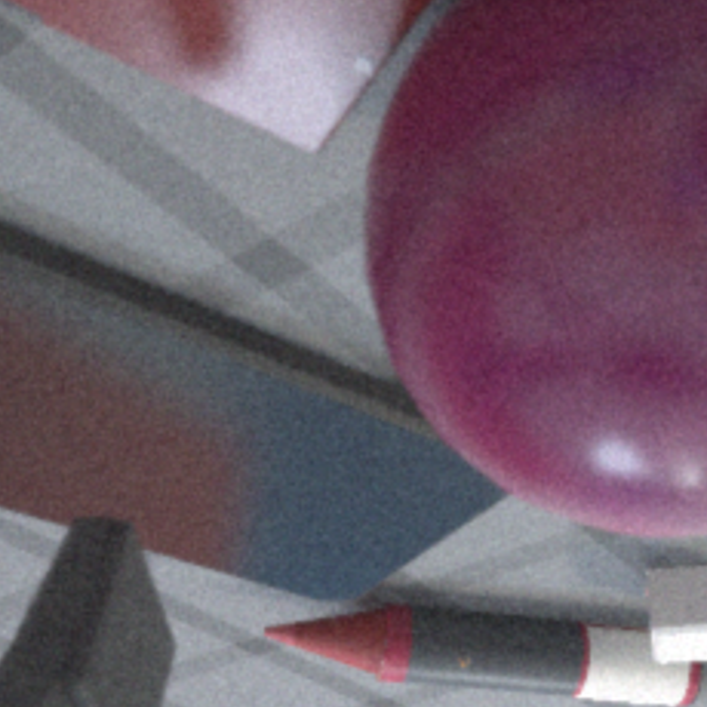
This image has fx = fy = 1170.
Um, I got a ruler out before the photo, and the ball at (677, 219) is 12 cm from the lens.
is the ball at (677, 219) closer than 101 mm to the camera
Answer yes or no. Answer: No
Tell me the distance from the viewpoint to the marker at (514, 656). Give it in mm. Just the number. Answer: 336
